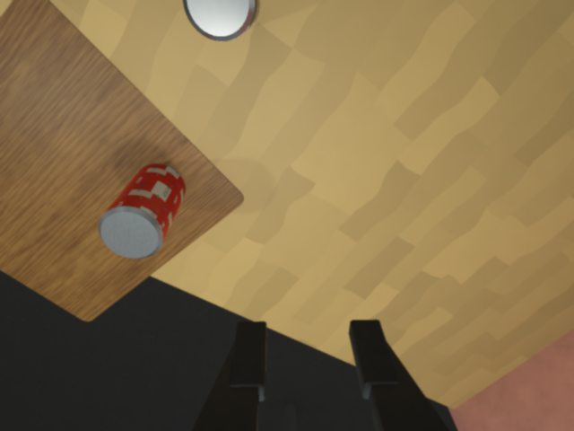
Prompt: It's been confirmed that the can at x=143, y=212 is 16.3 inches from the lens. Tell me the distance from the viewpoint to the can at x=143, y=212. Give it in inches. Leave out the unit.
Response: 16.3

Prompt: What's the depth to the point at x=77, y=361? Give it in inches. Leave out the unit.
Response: 73.9

